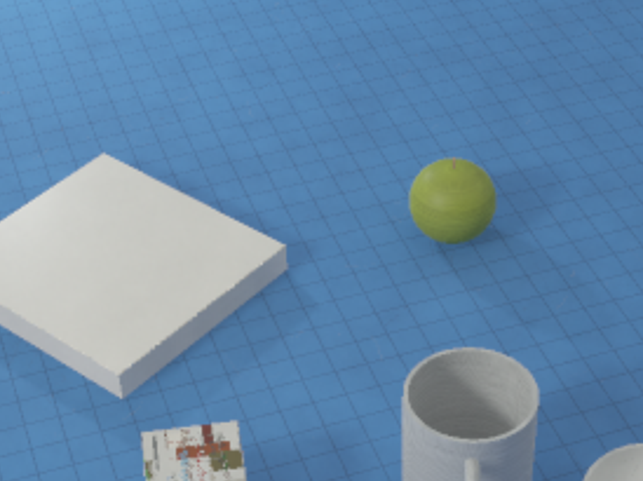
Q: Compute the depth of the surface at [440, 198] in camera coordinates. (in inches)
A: 50.3 inches
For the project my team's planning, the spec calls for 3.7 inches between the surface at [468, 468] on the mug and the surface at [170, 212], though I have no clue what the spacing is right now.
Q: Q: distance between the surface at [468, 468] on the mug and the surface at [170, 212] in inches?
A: 16.7 inches
